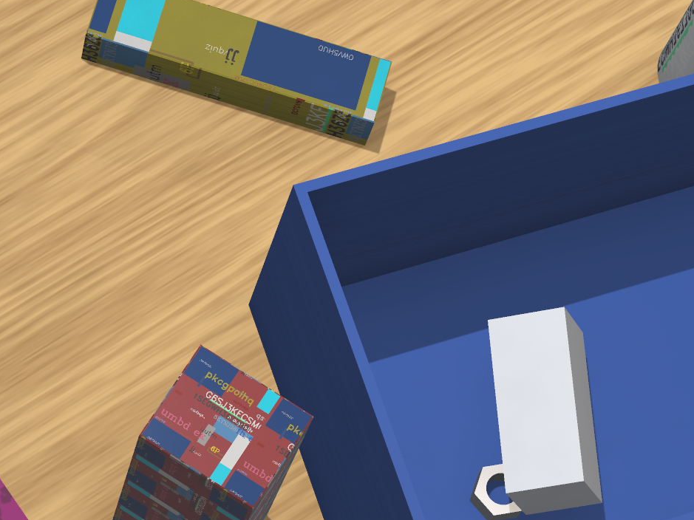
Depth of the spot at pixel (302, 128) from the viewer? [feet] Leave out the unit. 7.4
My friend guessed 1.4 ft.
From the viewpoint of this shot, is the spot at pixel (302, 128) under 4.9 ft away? no
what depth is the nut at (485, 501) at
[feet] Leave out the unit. 7.1
